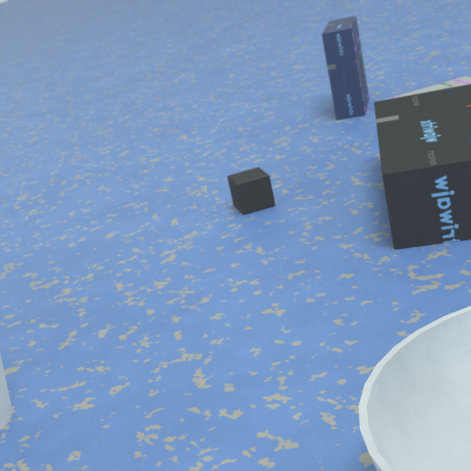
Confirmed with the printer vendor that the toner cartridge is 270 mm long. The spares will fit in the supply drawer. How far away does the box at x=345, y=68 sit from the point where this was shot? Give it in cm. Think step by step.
True span ≈ 10.1 cm
Opposite edges: (338, 19), (353, 117)
Span in the image = √((353 − 338)² + (117 − 19)²) = 99 px
Focal length ≈ 890 px
Distance = focal length × true span / span in the image = 890 × 10.1 / 99 = 90.8 cm
